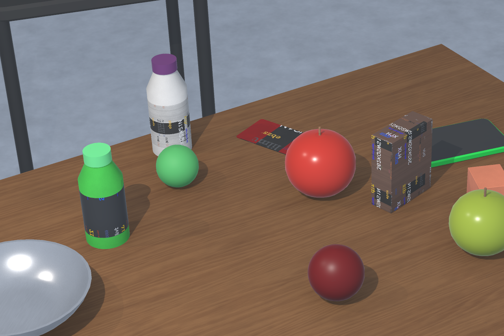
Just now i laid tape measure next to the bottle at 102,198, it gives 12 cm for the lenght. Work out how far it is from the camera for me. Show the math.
True span ~ 12.0 cm (as stated)
Edge pixels: (95, 142), (109, 248)
Span in pixels = sqrt((109 - 95)**2 + (248 - 142)**2) = 107 px
Focal length ~ 1250 px
Depth = focal length * true span / span in pixels = 1250 * 12.0 / 107 = 140.2 cm
